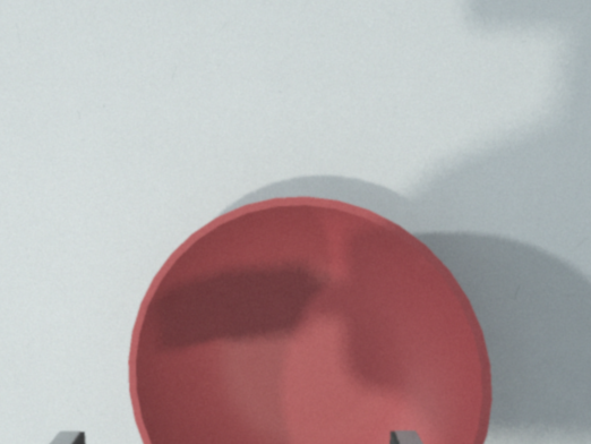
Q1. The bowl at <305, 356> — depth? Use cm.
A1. 20.2 cm

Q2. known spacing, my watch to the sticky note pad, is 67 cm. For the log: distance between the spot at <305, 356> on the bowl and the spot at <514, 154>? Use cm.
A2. 11.1 cm

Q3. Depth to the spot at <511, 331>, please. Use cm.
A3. 19.5 cm

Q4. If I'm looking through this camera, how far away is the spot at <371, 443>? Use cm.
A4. 19.5 cm

